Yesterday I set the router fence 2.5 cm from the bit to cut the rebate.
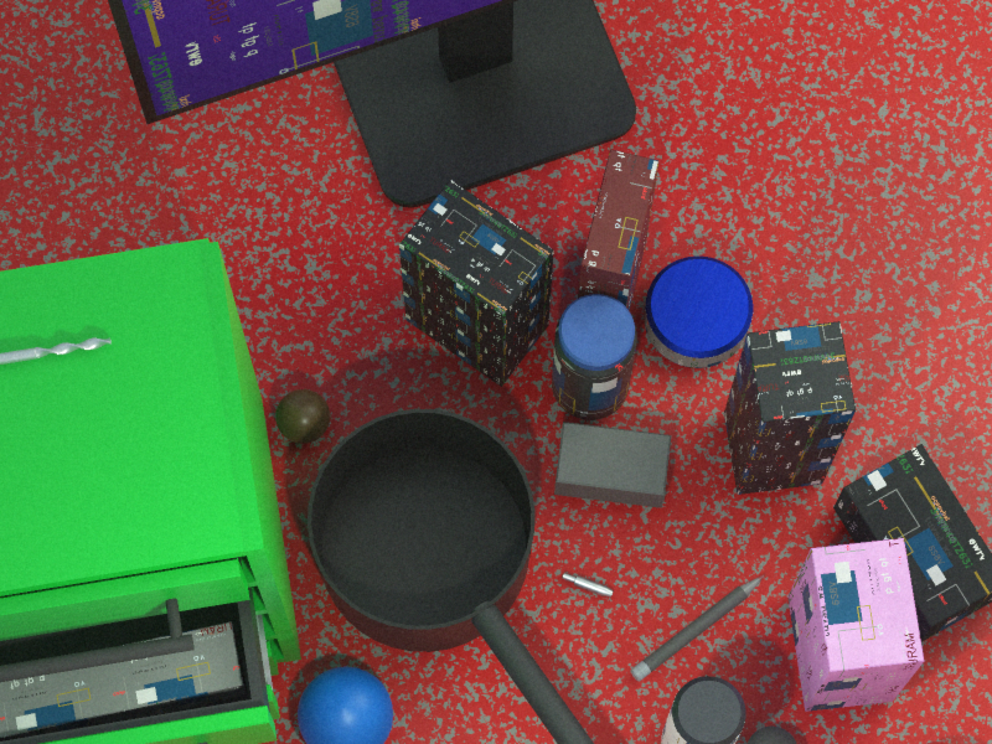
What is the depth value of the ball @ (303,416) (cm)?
approximately 208 centimeters
